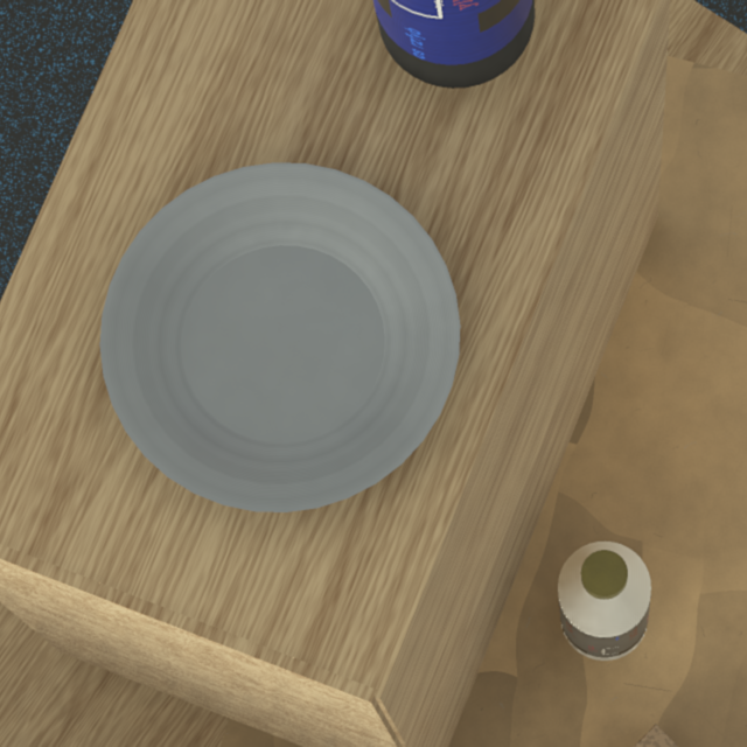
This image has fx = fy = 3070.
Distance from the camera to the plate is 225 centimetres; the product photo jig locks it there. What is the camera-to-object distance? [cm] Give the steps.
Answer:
Distance from the camera = 225.0 cm (from the question)
There's nothing to calculate: the depth is 225.0 cm.
